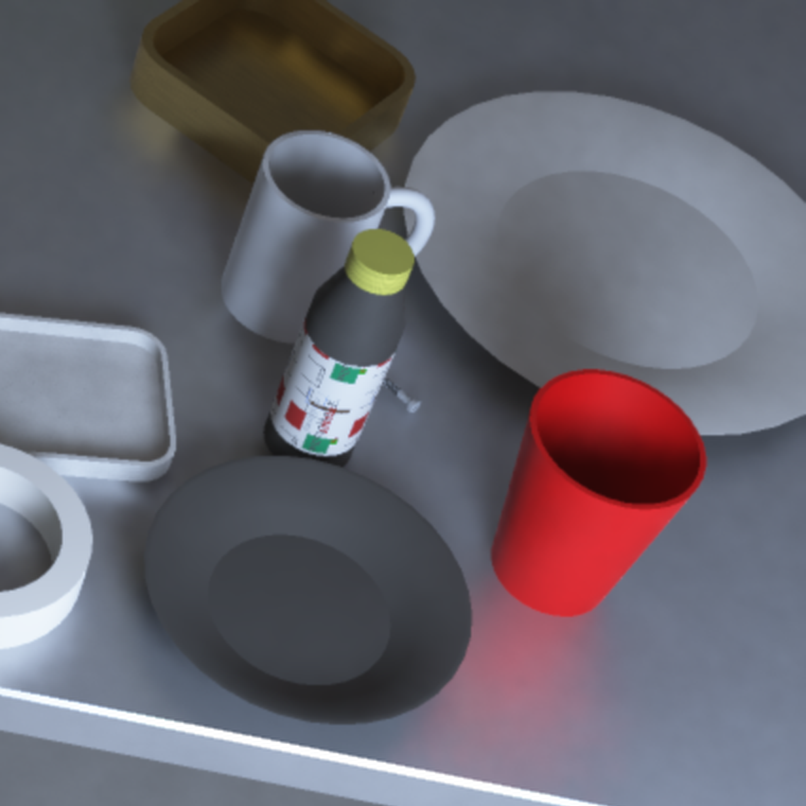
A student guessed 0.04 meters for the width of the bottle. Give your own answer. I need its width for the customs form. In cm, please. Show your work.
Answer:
Depth ~ 125.1 cm
Edge pixels: (301, 331), (389, 366)
Size in pixels = sqrt((389 - 301)**2 + (366 - 331)**2) = 95 px
Focal length ~ 2650 px
Actual size = depth * size in pixels / focal length = 125.1 * 95 / 2650 = 4.5 cm
